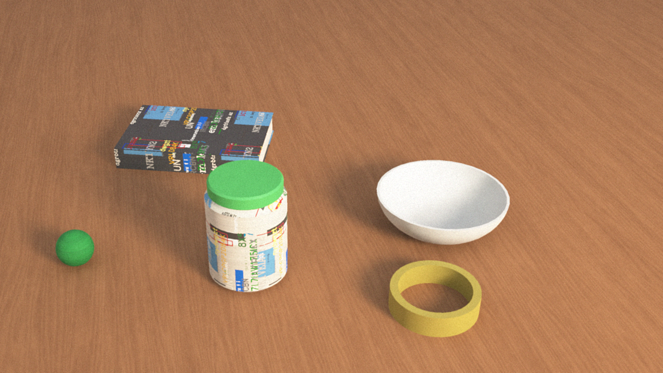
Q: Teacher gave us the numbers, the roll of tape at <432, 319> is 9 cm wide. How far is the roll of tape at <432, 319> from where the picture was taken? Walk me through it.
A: Actual span = 9.0 cm, as given
Edge pixels: (389, 292), (479, 304)
Apparent span = sqrt((479 - 389)**2 + (304 - 292)**2) = 91 px
Focal length ~ 790 px
Depth = focal length * actual span / apparent span = 790 * 9.0 / 91 = 78.1 cm
